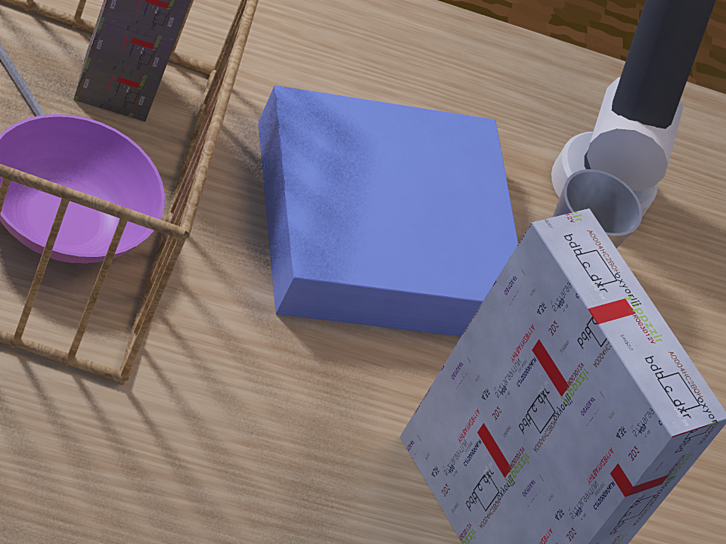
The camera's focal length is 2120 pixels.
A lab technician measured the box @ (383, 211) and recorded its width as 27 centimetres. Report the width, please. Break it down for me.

Real size = 27.0 cm (from the question)
There's nothing to calculate: the width is 27.0 cm.
